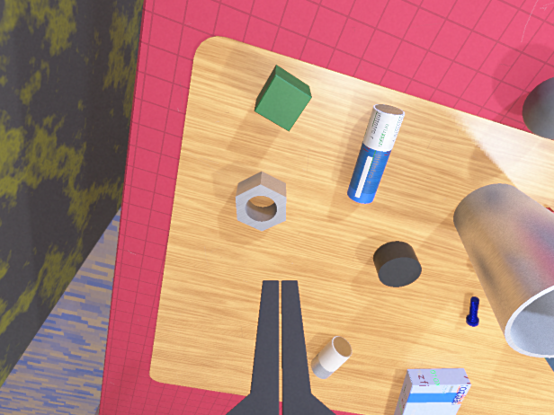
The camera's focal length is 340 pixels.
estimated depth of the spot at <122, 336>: 40 centimetres
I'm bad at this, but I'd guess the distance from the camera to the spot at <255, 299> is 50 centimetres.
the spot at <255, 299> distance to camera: 36 centimetres
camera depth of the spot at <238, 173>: 27 centimetres
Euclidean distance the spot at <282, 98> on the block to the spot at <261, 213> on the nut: 10 centimetres
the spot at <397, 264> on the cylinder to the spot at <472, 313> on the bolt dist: 13 centimetres
